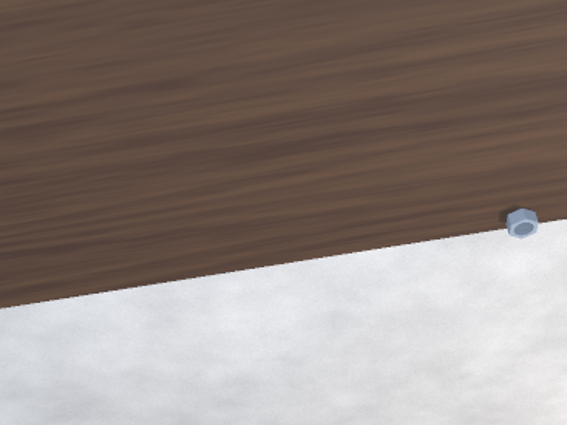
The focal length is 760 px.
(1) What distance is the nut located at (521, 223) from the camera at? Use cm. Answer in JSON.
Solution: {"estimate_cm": 25.4}
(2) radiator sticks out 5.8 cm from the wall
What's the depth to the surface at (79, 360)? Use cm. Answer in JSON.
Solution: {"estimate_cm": 31.9}
